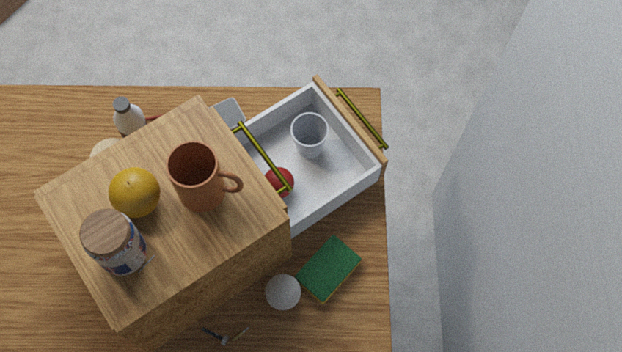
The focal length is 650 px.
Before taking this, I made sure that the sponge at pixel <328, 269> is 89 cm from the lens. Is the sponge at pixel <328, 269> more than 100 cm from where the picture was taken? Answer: no
